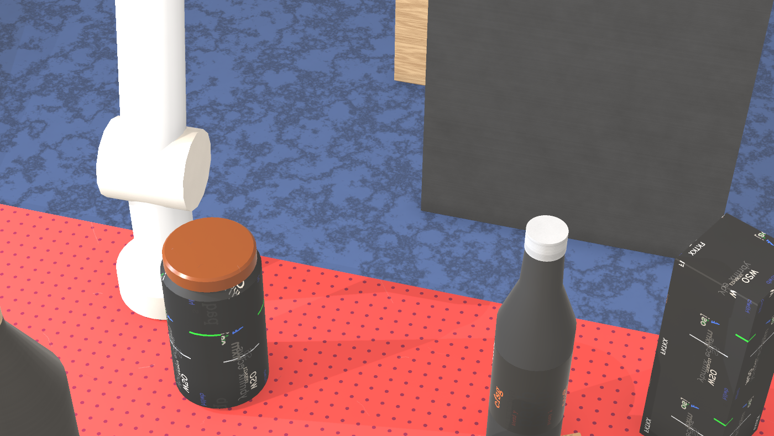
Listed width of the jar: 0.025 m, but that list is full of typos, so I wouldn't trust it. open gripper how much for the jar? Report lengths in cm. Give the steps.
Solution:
Depth ≈ 110.9 cm
Edges: (166, 316), (264, 309)
Size in the image = √((264 − 166)² + (316 − 309)²) = 98 px
Focal length ≈ 1400 px
Physical size = depth × size in the image ÷ focal length = 110.9 × 98 ÷ 1400 = 7.8 cm
